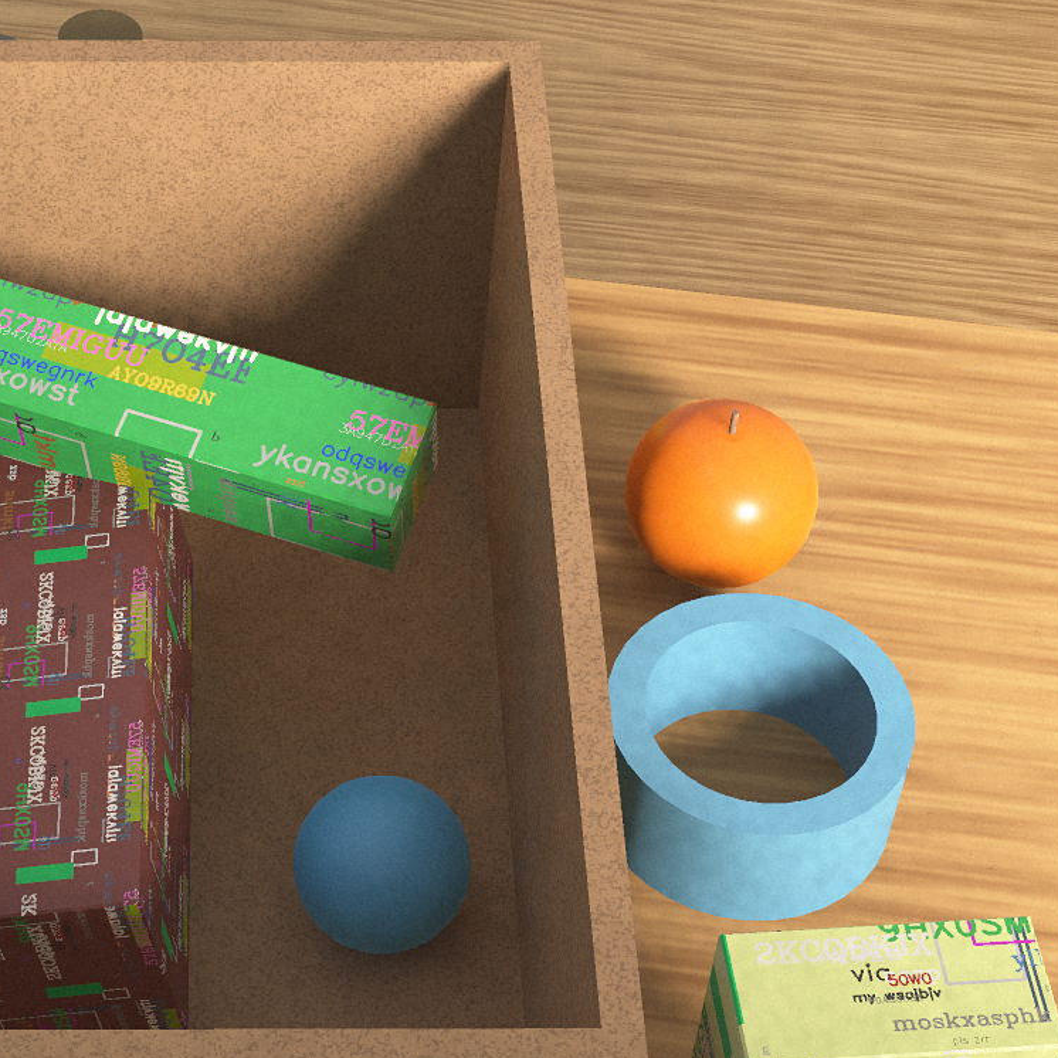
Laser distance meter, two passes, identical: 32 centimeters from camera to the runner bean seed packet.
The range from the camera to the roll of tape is 100.5 centimeters.
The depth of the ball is 91.2 centimeters.
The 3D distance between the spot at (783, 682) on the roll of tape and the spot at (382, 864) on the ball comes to 17.8 centimeters.
